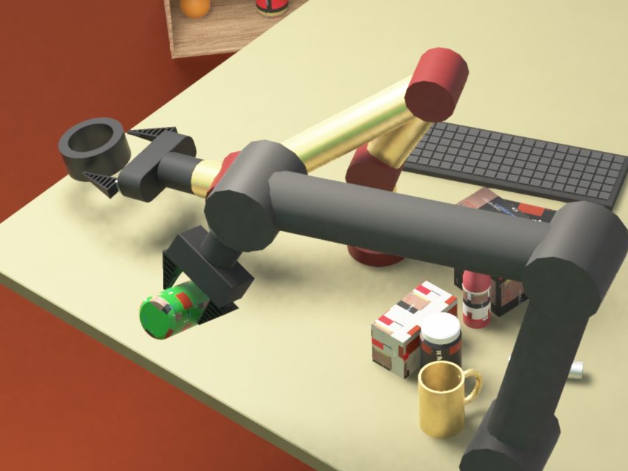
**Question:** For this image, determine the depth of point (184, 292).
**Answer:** About 3.66 m.

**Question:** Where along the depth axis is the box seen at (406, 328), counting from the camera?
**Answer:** About 3.87 m.

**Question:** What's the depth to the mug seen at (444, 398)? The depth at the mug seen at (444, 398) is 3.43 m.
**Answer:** 3.43 m.

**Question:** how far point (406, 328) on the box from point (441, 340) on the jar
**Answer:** About 0.07 m.

